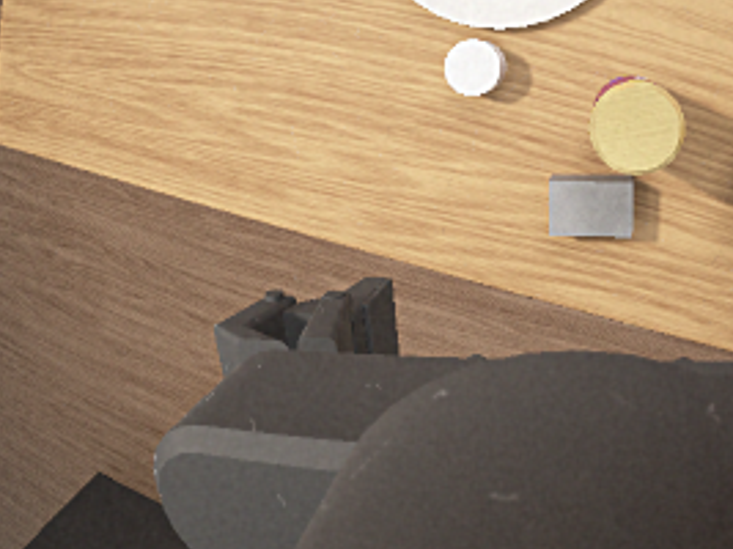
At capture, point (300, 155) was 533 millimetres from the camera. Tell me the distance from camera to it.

533 millimetres

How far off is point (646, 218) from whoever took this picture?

442 millimetres

